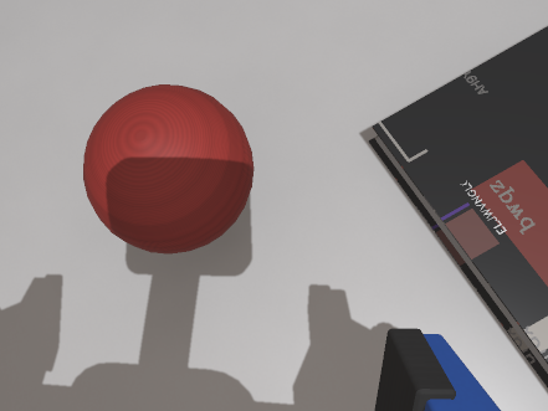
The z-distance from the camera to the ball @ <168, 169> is 0.115 m.
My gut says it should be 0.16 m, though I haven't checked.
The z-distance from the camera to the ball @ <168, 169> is 0.115 m.
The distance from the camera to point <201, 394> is 0.146 m.
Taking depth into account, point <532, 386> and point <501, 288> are 0.029 m apart.
